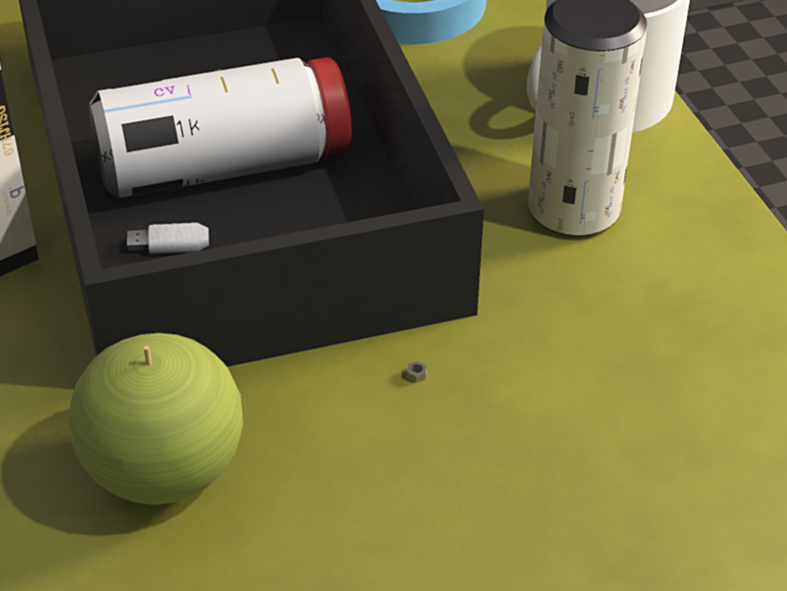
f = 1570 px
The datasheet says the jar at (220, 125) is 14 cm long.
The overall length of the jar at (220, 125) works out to 14 cm.
